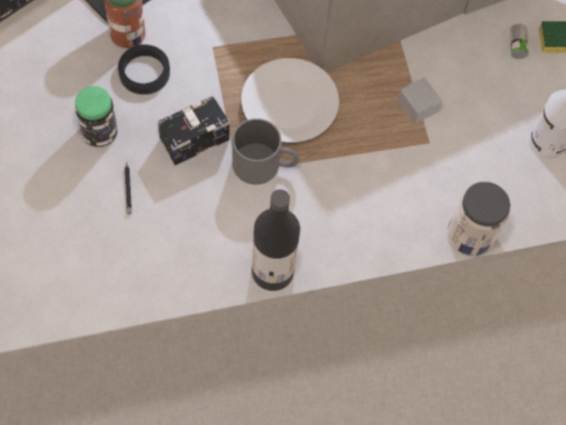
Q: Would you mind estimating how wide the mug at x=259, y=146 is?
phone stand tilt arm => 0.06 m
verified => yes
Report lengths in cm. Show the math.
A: Distance ≈ 194.4 cm
Endpoints: (234, 170), (280, 135)
Size in pixels = sqrt((280 - 234)^2 + (170 - 135)^2) = 58 px
Focal length ≈ 1070 px
True size = distance * size in pixels / focal length = 194.4 * 58 / 1070 = 10.5 cm
